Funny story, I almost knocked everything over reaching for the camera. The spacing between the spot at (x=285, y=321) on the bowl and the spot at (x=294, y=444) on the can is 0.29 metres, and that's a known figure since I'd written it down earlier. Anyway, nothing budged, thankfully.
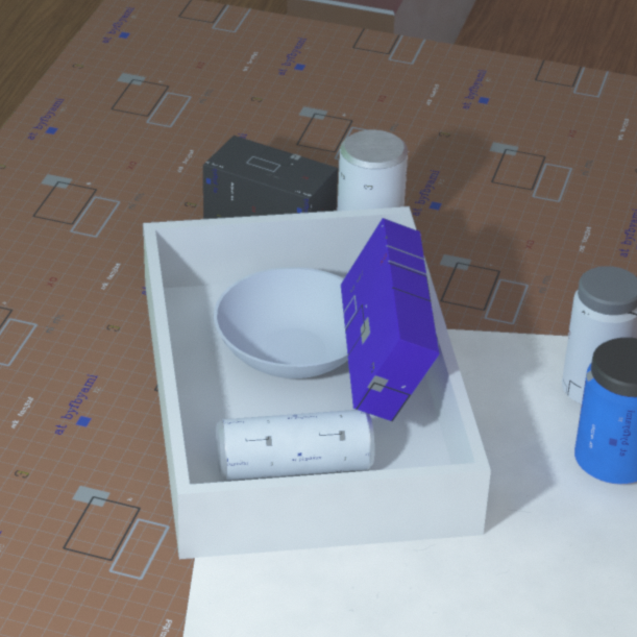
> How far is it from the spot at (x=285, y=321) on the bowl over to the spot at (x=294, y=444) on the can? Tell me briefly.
From what you told me, 0.29 metres.
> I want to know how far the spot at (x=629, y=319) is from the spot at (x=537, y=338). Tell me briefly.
Straight line: 0.21 metres.
